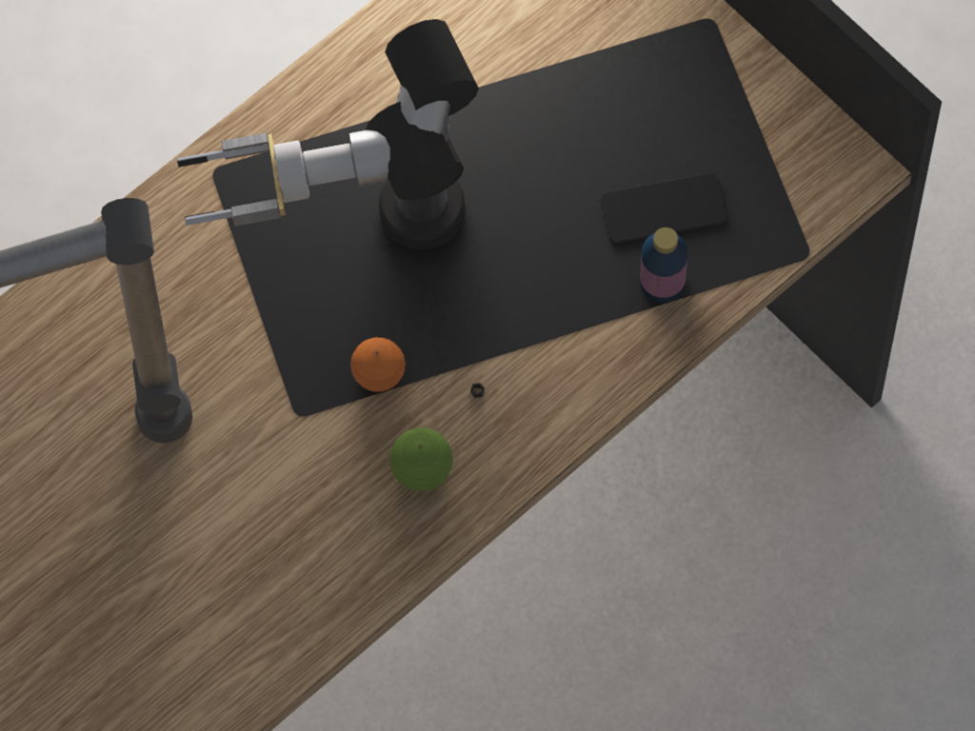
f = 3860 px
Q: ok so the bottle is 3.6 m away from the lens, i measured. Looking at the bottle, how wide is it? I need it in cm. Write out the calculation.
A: Distance ≈ 360.0 cm (as stated)
Endpoints: (641, 263), (685, 266)
Apparent span = sqrt((685 - 641)^2 + (266 - 263)^2) = 44 px
Actual span = distance * apparent span / focal length = 360.0 * 44 / 3860 = 4.1 cm
